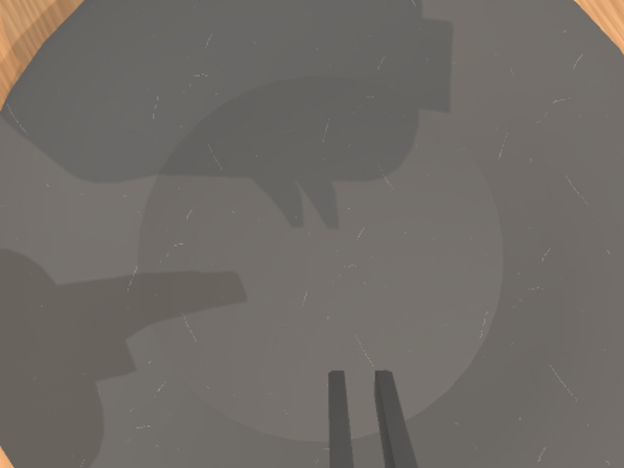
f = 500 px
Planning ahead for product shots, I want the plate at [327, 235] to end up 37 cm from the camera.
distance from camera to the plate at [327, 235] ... 15.7 cm
